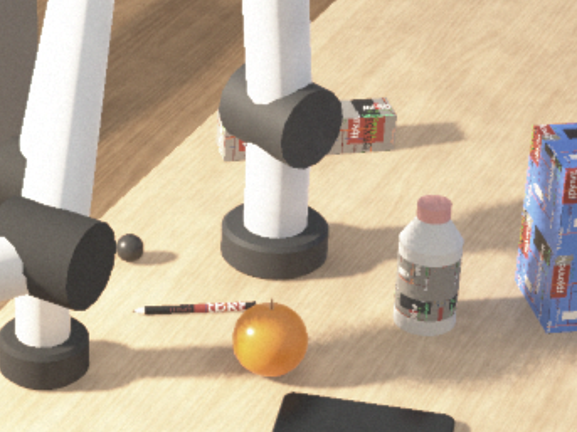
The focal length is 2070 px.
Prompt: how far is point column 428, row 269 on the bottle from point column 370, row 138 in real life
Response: Approx. 0.35 metres

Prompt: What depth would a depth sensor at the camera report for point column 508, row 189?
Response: Approx. 2.08 metres

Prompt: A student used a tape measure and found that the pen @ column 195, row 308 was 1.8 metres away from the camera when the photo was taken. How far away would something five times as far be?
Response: 9 metres

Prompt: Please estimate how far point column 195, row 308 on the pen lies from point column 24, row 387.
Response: Approx. 0.19 metres

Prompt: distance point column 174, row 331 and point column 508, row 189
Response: Approx. 0.42 metres

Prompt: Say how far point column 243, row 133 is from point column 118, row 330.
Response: Approx. 0.21 metres

